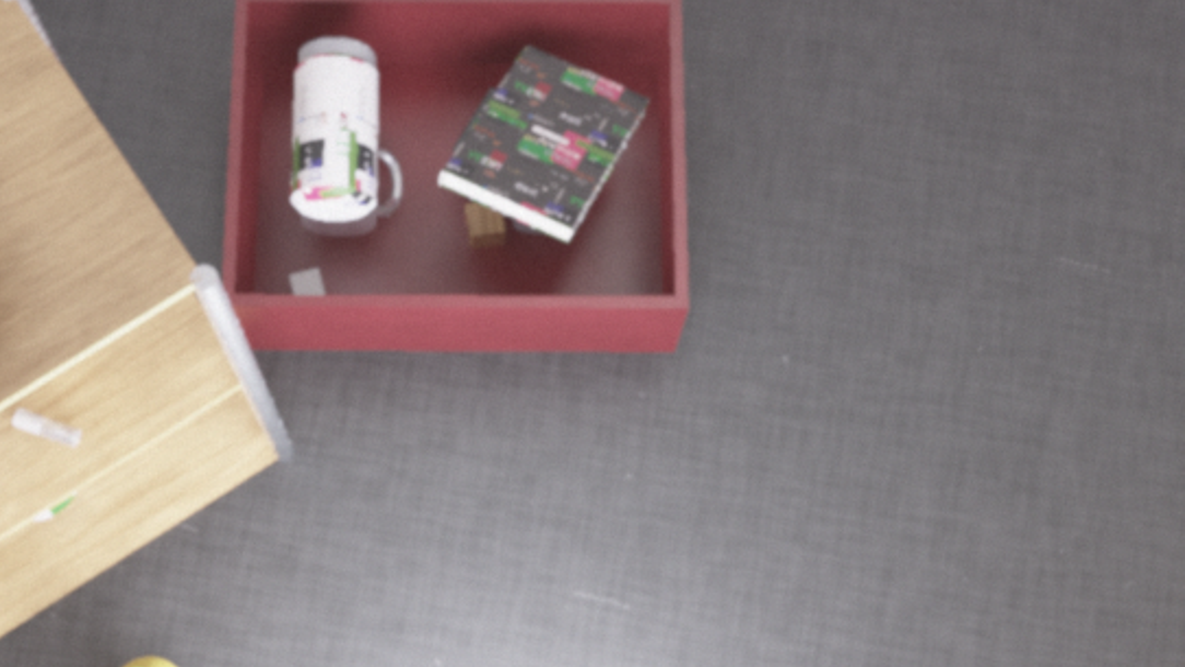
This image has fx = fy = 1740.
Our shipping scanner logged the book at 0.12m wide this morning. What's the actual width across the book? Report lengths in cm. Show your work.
Physical size: about 12.0 cm, as given
Answer: 12.0 cm
